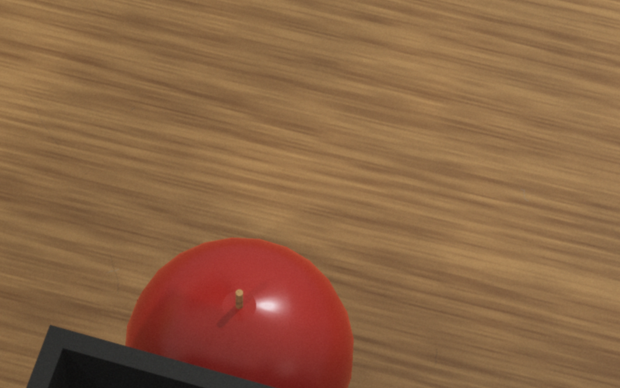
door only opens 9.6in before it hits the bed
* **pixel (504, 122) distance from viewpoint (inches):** 41.1
